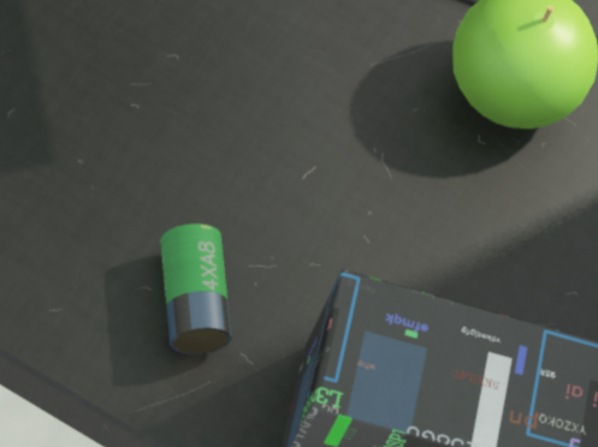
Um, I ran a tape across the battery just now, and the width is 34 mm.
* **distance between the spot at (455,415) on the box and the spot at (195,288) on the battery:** 176 mm
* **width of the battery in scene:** 34 mm
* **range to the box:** 1326 mm
